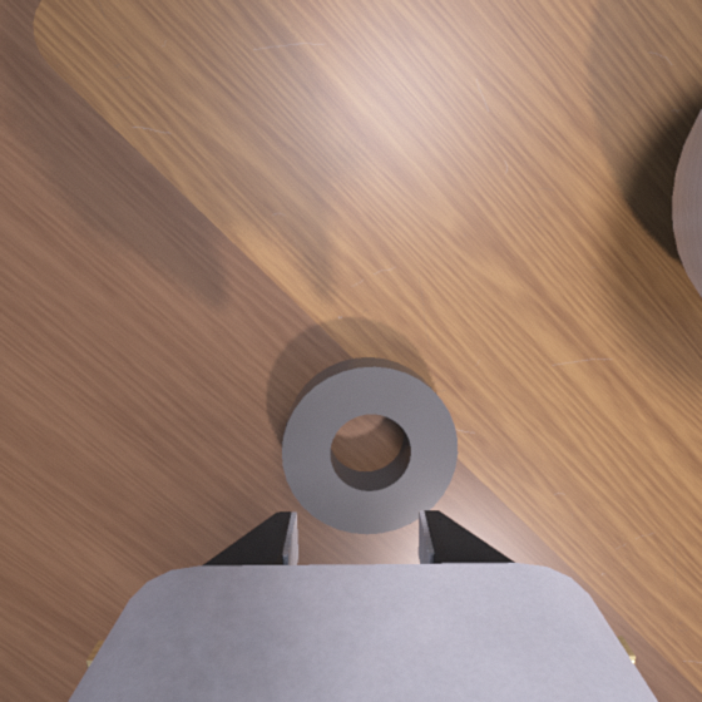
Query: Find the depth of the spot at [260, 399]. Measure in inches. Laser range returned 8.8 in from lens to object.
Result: 8.8 in, going by the figure you gave.
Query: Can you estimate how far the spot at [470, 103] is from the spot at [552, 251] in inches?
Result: Straight line: 2.7 in.
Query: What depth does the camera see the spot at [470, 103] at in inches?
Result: The camera is 8.1 in from the spot at [470, 103].
